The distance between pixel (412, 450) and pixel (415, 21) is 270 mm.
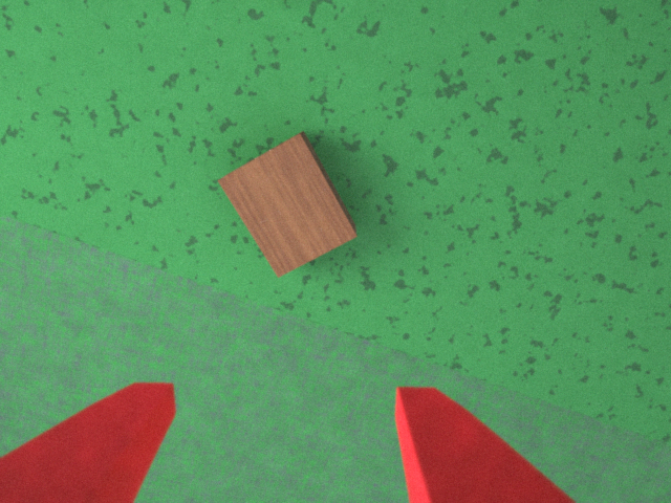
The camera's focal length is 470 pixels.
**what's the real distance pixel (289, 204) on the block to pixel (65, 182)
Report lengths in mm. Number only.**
157

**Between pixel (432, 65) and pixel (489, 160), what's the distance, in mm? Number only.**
72

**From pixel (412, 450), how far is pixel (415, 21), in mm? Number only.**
270

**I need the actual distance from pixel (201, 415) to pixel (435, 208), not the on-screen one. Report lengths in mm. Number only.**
1258

